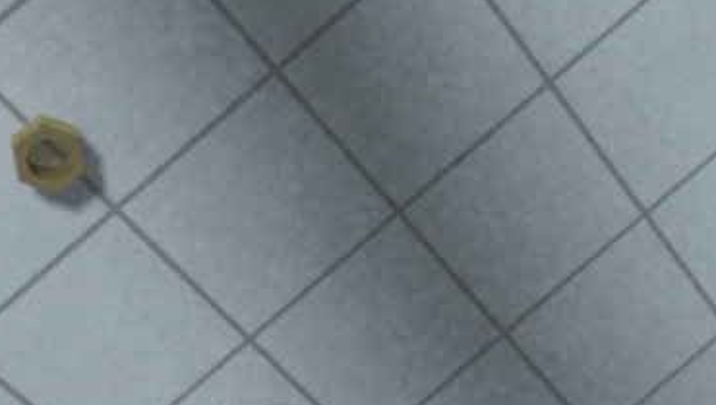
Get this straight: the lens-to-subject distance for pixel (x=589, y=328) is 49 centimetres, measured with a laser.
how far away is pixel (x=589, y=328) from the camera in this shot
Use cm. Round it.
49 centimetres
